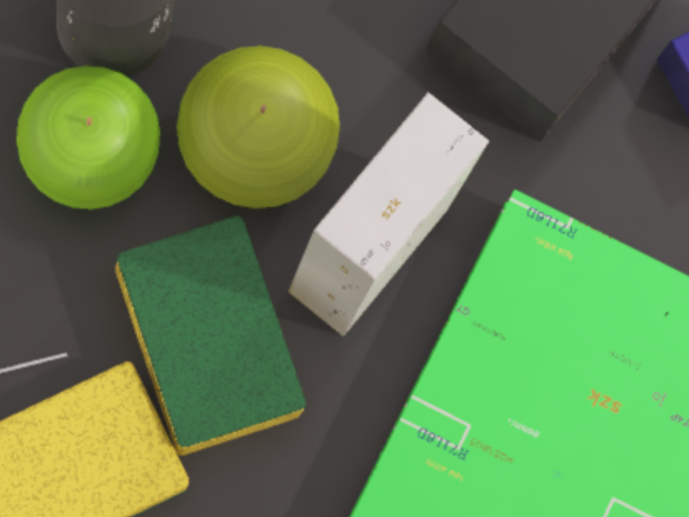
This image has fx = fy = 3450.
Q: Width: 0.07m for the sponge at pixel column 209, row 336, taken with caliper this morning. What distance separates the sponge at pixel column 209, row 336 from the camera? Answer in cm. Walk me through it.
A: Actual size ~ 7.0 cm, as given
Edge pixels: (144, 356), (274, 313)
Size in the image = sqrt((274 - 144)**2 + (356 - 313)**2) = 137 px
Depth = focal length * actual size / size in the image = 3450 * 7.0 / 137 = 176.3 cm
